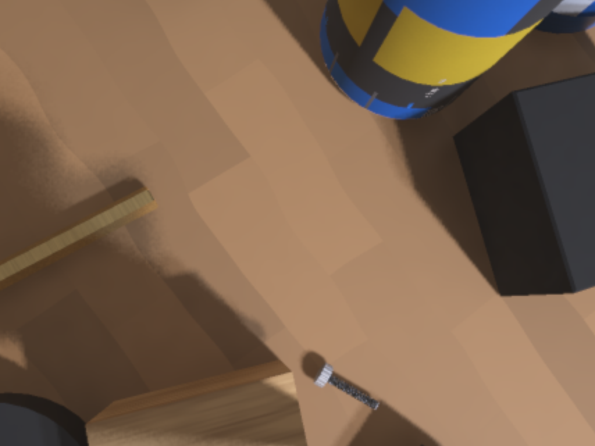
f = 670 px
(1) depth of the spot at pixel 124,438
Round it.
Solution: 16 centimetres
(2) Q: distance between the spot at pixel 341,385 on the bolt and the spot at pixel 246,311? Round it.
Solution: 4 centimetres
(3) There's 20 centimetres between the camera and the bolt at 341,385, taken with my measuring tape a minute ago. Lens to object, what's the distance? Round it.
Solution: 20 centimetres
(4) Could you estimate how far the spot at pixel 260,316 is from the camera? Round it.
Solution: 20 centimetres
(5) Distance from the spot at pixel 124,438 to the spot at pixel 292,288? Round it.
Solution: 7 centimetres
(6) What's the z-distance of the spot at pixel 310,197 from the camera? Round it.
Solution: 21 centimetres
